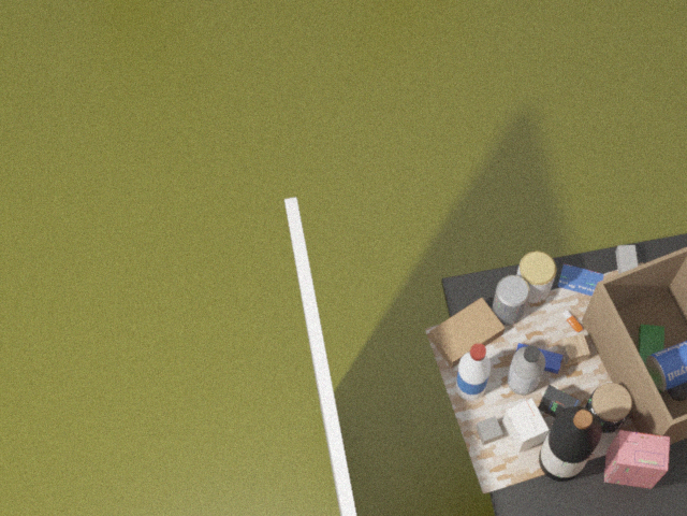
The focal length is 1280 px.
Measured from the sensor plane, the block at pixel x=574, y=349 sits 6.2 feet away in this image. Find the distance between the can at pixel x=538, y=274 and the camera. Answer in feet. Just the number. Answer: 6.2
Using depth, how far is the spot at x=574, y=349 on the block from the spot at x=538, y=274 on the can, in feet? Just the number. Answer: 0.4
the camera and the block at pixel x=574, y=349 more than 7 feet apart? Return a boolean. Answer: false
